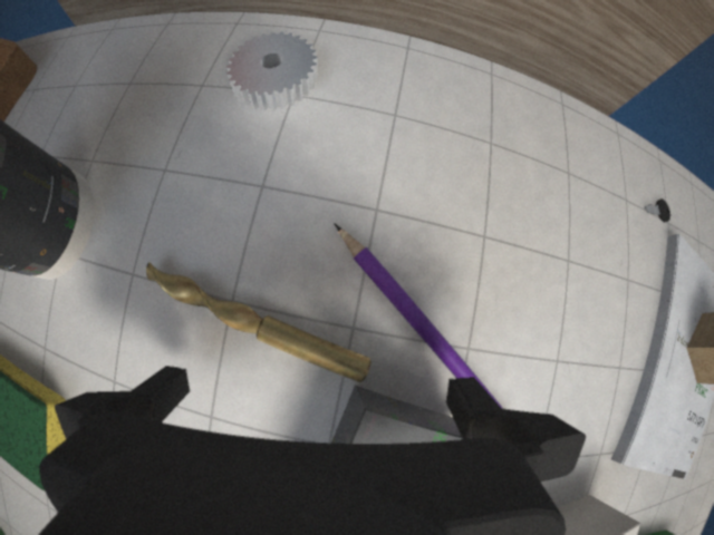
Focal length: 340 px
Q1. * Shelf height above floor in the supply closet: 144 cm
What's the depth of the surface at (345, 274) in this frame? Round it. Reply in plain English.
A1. The surface at (345, 274) sits about 16 cm away.

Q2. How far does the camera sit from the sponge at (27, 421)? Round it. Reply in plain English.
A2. Somewhere near 11 cm.

